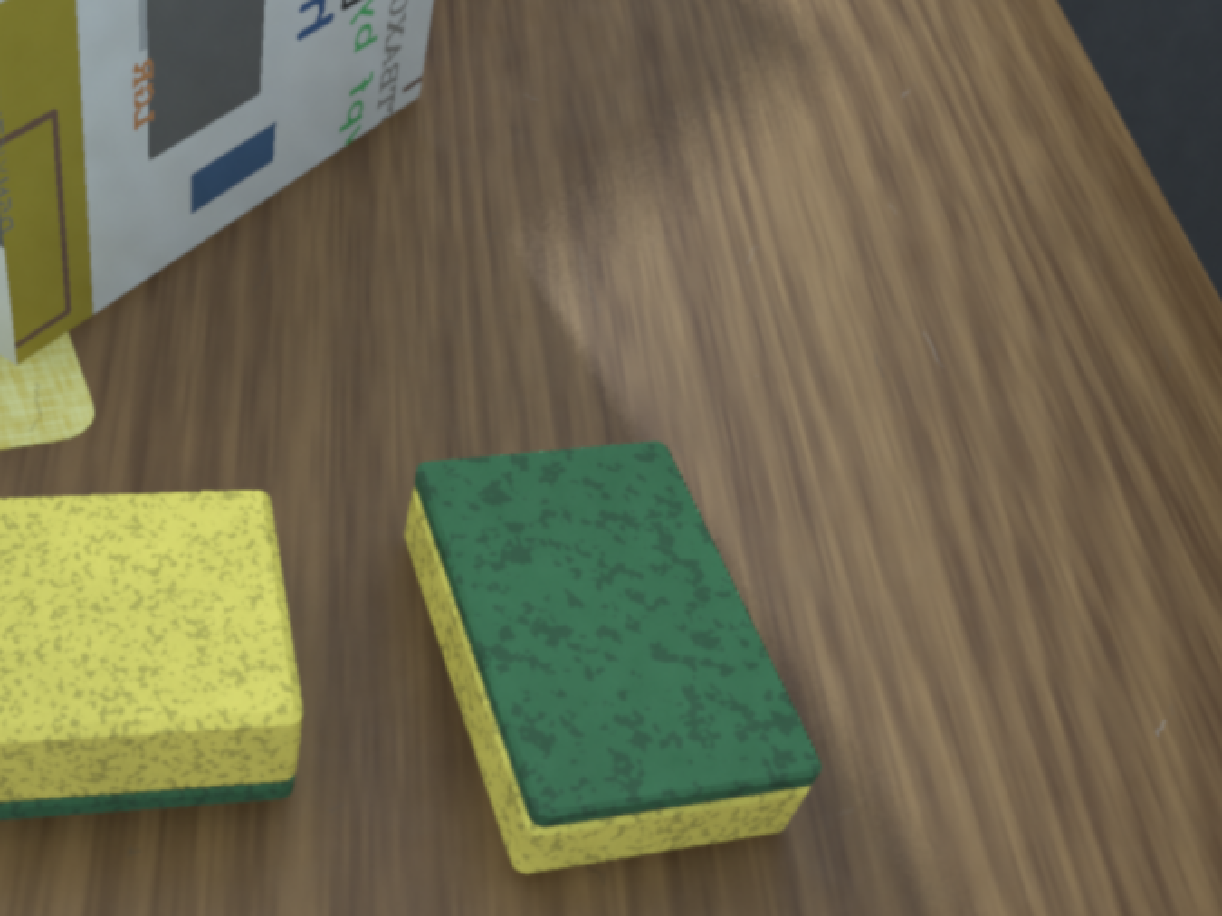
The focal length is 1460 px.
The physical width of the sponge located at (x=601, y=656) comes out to 6.5 centimeters.
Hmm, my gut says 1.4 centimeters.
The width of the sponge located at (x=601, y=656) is 6.5 centimeters.
